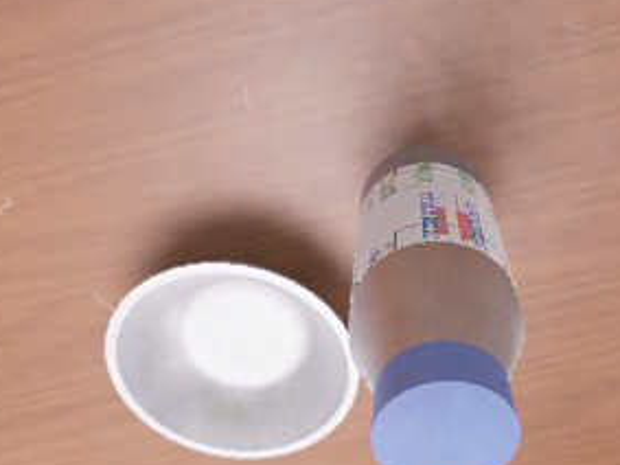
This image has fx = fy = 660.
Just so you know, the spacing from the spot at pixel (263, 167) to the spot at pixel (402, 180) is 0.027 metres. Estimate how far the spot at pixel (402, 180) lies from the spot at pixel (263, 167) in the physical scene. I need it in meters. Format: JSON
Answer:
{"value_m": 0.027}
